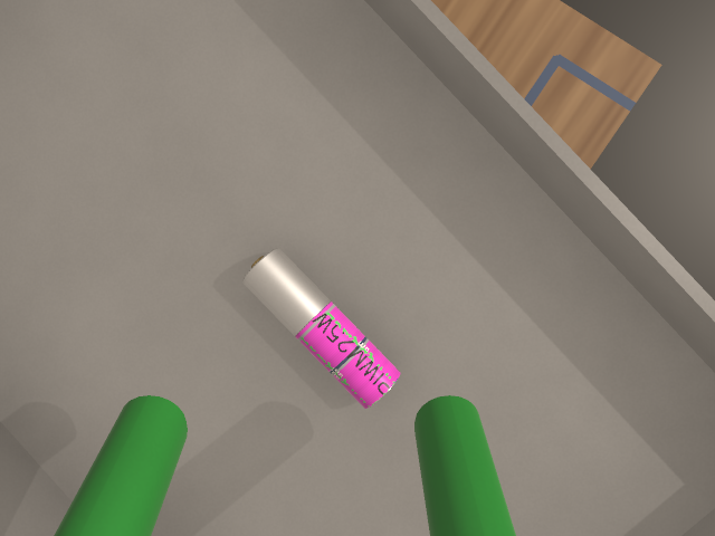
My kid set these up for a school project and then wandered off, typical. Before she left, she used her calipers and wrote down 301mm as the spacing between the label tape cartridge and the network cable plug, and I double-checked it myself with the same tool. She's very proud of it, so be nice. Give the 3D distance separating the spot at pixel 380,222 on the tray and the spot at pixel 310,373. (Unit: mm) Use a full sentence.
The direct distance between the spot at pixel 380,222 on the tray and the spot at pixel 310,373 works out to 49mm.
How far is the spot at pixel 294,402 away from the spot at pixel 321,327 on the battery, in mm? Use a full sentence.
From the spot at pixel 321,327 on the battery to the spot at pixel 294,402 it is 30mm.
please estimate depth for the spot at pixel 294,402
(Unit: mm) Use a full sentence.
Along the camera's viewing axis, the spot at pixel 294,402 is 173mm out.
